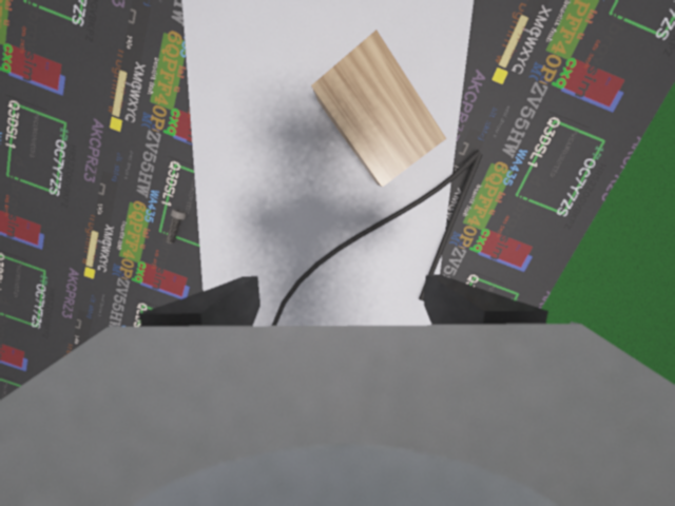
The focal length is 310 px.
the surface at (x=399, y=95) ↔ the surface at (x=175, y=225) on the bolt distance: 0.22 m
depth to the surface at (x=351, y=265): 0.3 m
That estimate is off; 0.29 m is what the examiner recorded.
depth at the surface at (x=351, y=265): 0.29 m
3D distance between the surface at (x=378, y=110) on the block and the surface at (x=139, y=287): 0.28 m
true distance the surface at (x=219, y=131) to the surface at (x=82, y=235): 0.17 m
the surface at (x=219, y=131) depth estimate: 0.27 m
